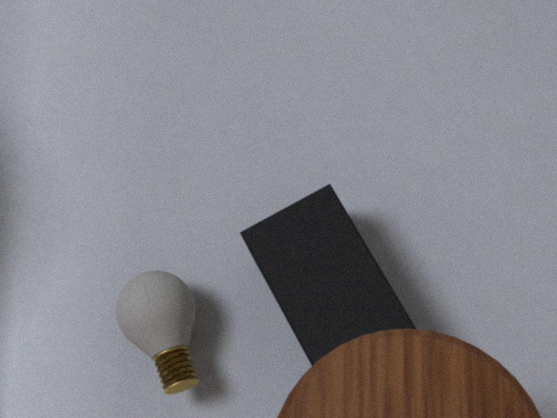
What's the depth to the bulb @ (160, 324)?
0.311 m.
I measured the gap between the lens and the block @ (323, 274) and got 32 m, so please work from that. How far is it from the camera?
32 m can't be right. It looks like about 0.304 m.
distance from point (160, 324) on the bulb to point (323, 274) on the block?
0.054 m.
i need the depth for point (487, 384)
0.211 m.
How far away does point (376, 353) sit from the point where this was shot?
0.217 m.
